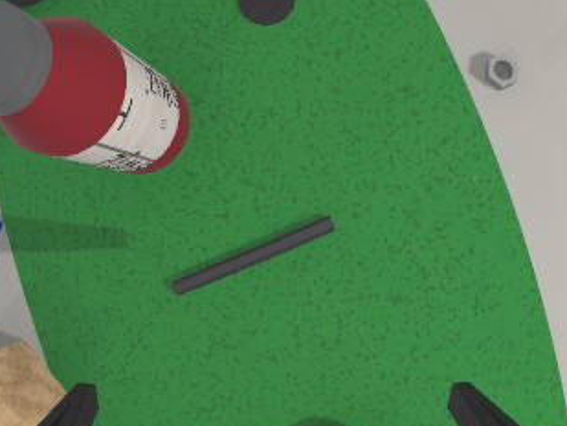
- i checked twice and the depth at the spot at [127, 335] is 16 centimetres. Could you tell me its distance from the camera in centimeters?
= 16
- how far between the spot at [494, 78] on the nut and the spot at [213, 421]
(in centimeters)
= 14
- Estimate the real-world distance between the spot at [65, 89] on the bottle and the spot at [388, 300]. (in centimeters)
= 10.7
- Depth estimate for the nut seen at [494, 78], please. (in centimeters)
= 14.1
